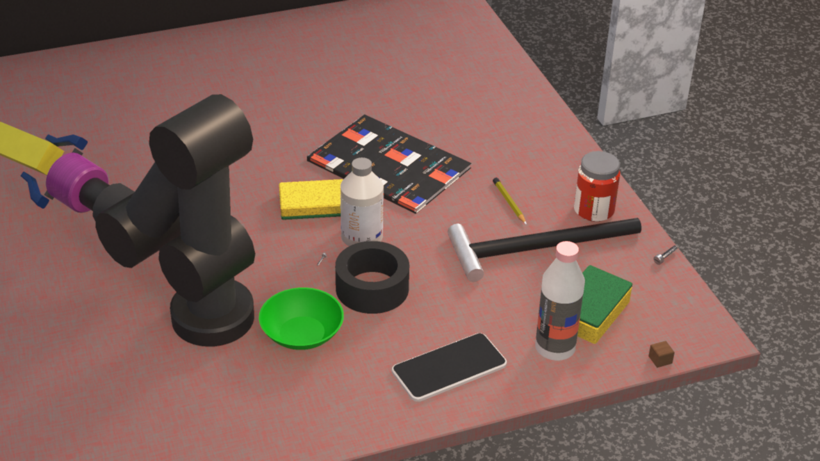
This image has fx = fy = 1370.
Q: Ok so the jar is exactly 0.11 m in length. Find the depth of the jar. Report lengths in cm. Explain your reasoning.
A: True size = 11.0 cm (from the question)
Opposite edges: (592, 221), (602, 152)
Size in the image = sqrt((602 - 592)^2 + (221 - 152)^2) = 70 px
Depth = focal length * true size / size in the image = 1370 * 11.0 / 70 = 215.3 cm
